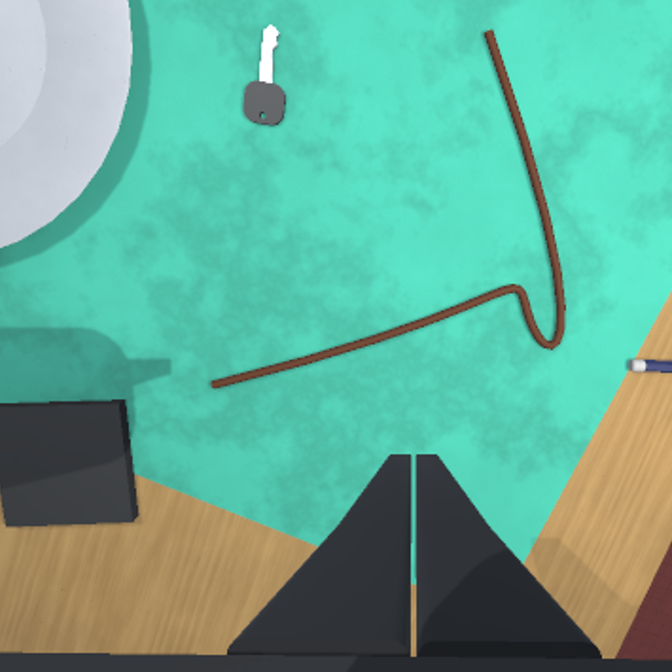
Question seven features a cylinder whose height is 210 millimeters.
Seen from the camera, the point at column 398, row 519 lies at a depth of 98 millimeters.
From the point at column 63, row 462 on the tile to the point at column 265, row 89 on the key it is 266 millimeters.
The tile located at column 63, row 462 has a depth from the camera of 355 millimeters.
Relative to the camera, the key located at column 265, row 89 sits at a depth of 301 millimeters.
